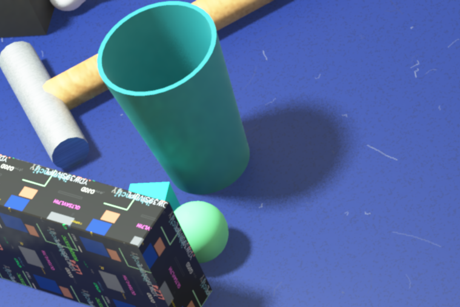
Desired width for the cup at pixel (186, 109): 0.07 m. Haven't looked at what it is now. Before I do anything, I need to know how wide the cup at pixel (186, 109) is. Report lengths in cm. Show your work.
Depth ≈ 181.7 cm
Endpoints: (126, 114), (231, 84)
Size in pixels = √((231 − 126)² + (114 − 84)²) = 109 px
Focal length ≈ 2850 px
Physical size = depth × size in pixels / focal length = 181.7 × 109 / 2850 = 6.9 cm
